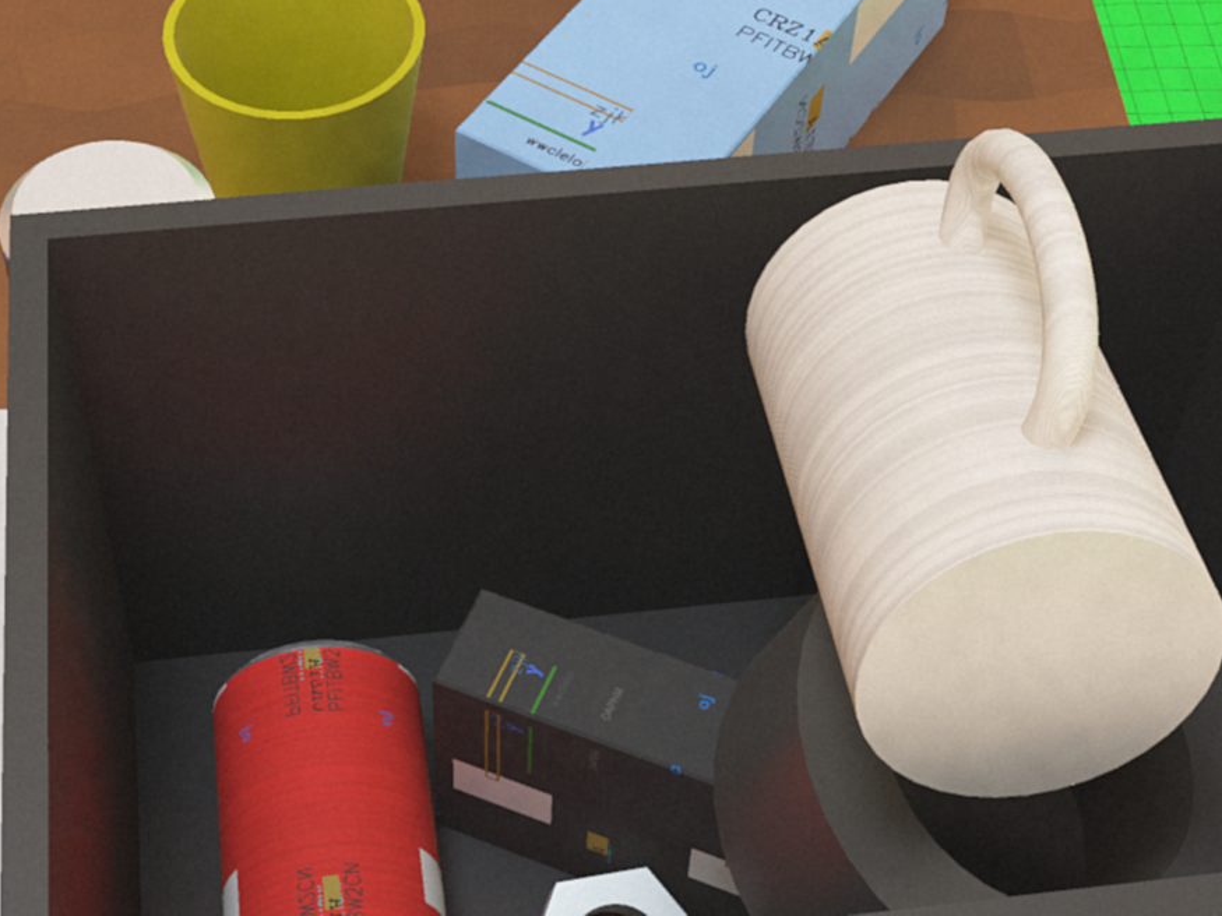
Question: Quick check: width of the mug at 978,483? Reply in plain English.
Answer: My estimate is 69 millimeters.

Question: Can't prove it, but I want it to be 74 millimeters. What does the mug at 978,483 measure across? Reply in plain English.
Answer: Maybe 69 millimeters.

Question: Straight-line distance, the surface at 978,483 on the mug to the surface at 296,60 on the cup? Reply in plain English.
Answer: approx 370 millimeters

